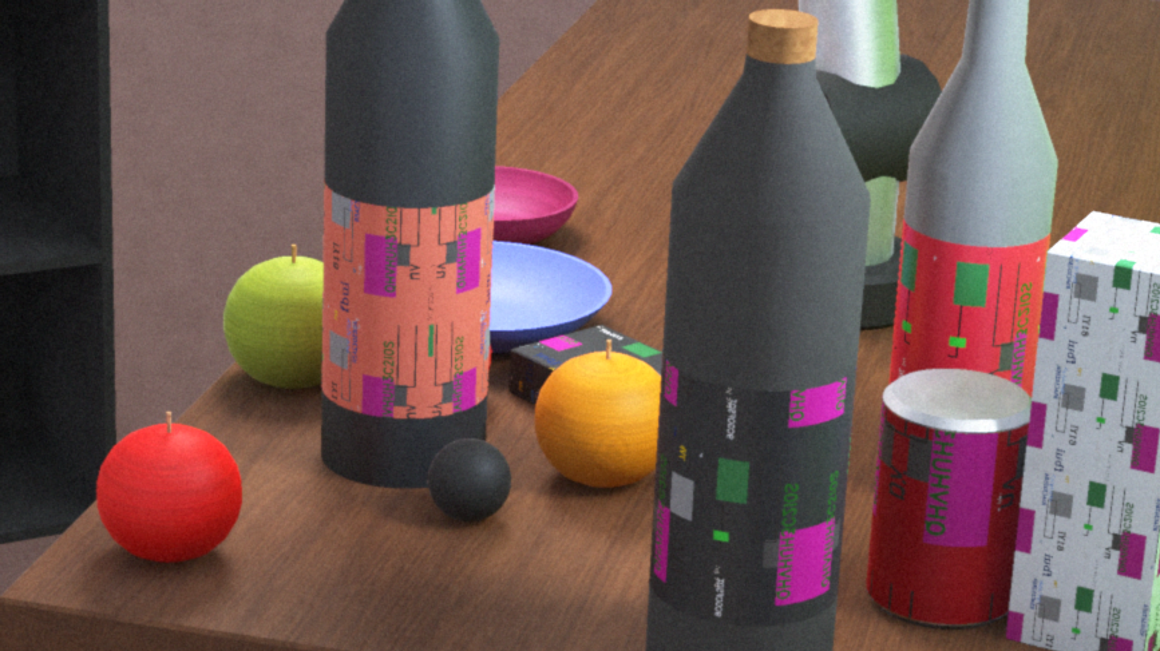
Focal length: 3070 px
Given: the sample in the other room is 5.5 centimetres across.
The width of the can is 7 centimetres.
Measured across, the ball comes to 4 centimetres.
